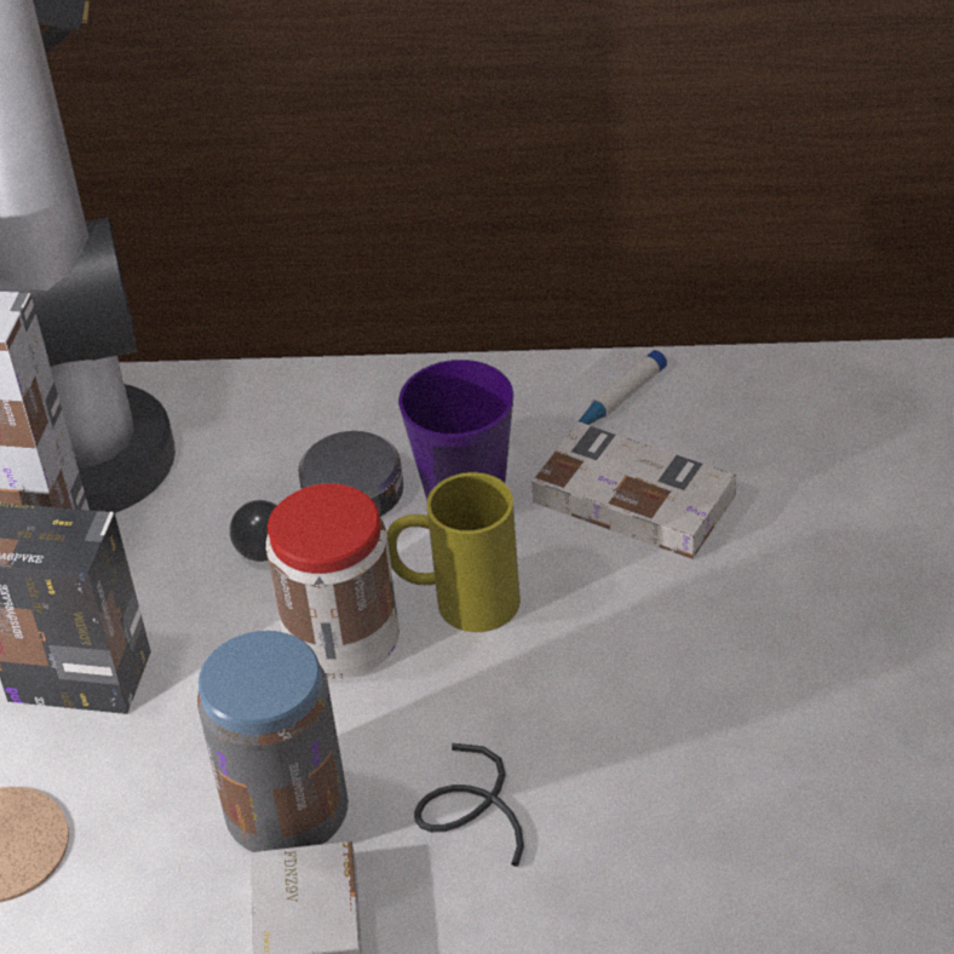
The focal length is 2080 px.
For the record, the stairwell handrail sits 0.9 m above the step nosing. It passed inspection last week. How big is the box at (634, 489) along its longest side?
0.15 m

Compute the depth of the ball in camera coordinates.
1.65 m

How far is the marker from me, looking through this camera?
1.77 m

